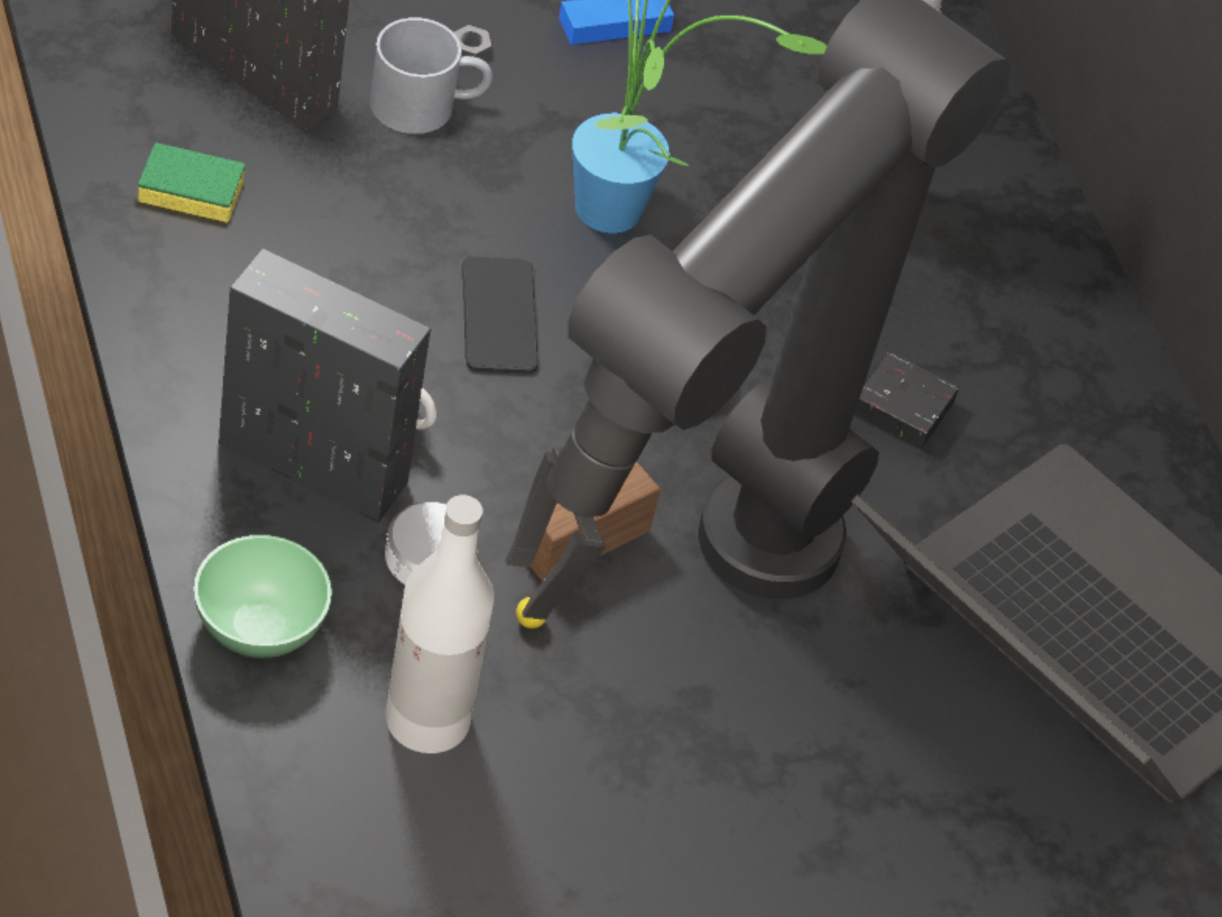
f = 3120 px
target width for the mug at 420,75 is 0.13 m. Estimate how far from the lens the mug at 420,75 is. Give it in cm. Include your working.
Real size ≈ 11.5 cm
Edge pixels: (377, 117), (455, 39)
Size in the image = sqrt((455 - 377)^2 + (117 - 39)^2) = 110 px
Distance = focal length * real size / size in the image = 3120 * 11.5 / 110 = 326.2 cm
